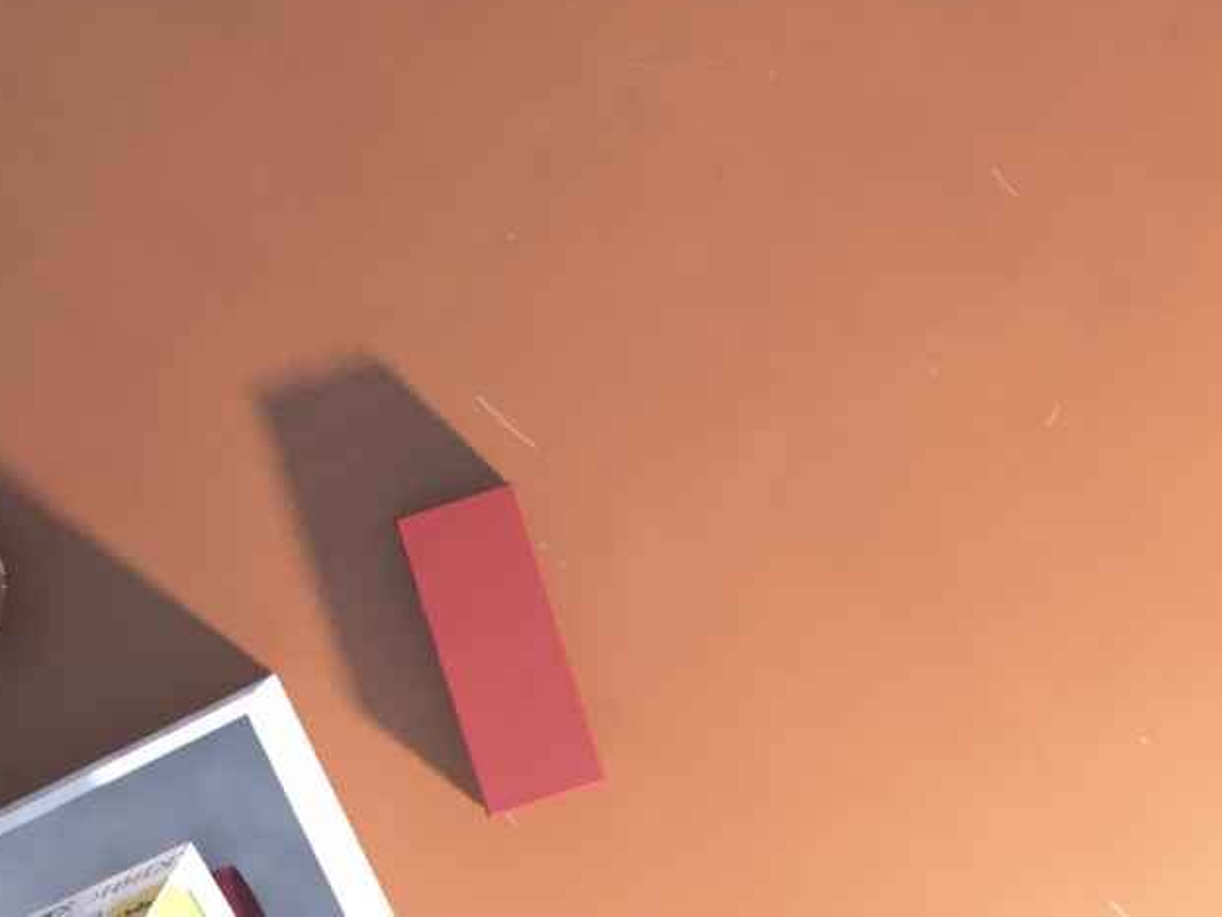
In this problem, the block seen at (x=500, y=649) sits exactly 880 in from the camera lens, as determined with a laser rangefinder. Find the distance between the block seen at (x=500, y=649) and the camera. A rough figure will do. 880 in can't be right. It looks like about 37 in.
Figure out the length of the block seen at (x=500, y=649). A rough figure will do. Approx. 5 in
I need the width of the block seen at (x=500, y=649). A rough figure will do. Approx. 2 in
